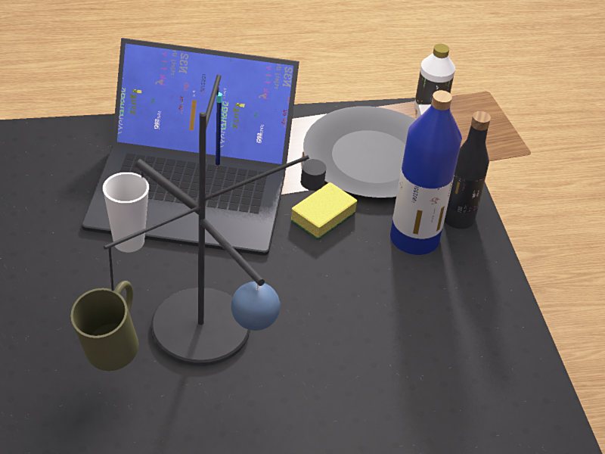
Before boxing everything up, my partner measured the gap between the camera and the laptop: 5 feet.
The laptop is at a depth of 5 feet.
